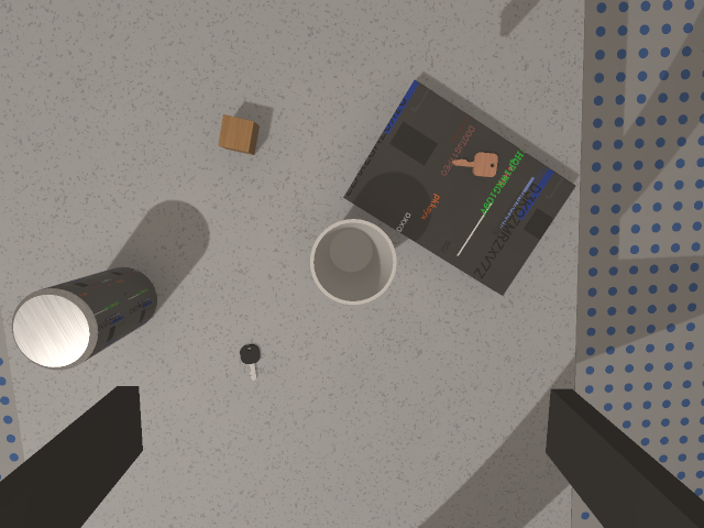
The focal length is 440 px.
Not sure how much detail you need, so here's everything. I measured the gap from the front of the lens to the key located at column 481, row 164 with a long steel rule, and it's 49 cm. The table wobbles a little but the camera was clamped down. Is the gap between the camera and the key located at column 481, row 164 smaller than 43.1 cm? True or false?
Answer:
False
